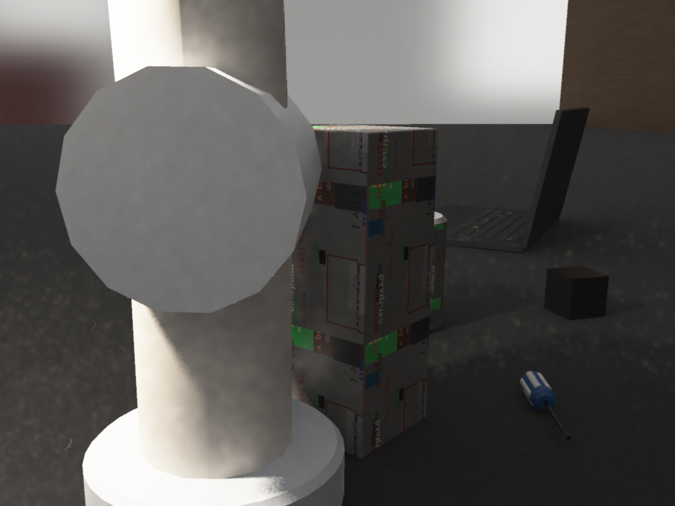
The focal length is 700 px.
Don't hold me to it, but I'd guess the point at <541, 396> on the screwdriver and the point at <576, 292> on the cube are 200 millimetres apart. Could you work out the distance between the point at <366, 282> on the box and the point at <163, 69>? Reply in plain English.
Measured point to point, the point at <366, 282> on the box and the point at <163, 69> are 179 millimetres apart.
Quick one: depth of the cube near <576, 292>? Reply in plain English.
The z-distance from the camera to the cube near <576, 292> is 705 millimetres.
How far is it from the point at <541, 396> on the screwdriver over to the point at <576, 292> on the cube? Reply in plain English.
A straight line from the point at <541, 396> on the screwdriver to the point at <576, 292> on the cube would be 237 millimetres long.
